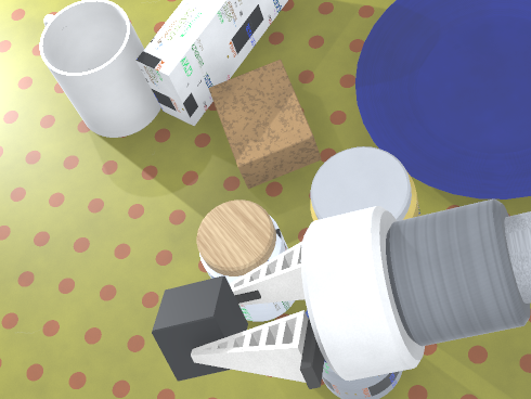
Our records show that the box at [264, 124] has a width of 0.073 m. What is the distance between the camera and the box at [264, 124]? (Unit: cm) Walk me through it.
Physical span = 7.3 cm, as given
Edge pixels: (227, 138), (301, 109)
Span in pixels = sqrt((301 - 227)^2 + (138 - 109)^2) = 79 px
Focal length ≈ 1100 px
Depth = focal length * physical span / span in pixels = 1100 * 7.3 / 79 = 101.6 cm
